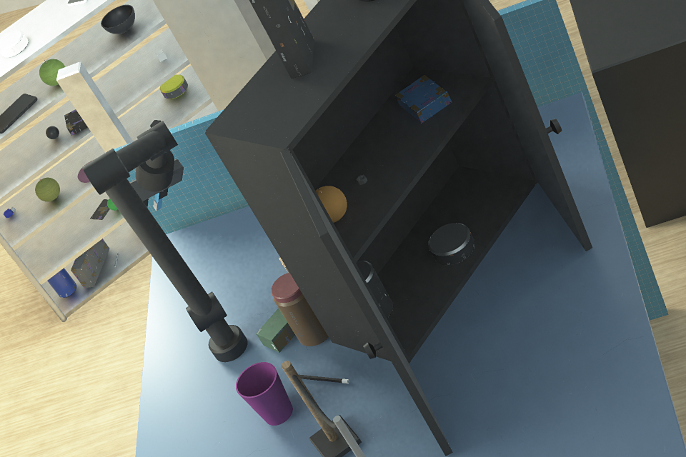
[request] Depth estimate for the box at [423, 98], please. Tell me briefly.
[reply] Maybe 8.4 feet.
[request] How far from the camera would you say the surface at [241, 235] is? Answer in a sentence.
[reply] I'd say 9.8 feet.
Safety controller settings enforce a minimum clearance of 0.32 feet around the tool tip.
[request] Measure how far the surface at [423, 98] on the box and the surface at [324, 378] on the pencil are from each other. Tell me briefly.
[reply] ~1.8 feet
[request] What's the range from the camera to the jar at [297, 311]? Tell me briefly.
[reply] 8.5 feet or so.
